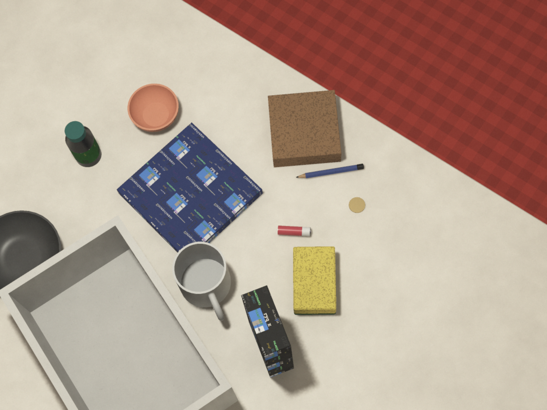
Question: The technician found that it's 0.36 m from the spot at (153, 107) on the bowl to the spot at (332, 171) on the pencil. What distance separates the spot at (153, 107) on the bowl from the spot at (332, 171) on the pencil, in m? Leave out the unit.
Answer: 0.36

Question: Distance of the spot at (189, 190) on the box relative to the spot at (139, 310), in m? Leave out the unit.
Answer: 0.23

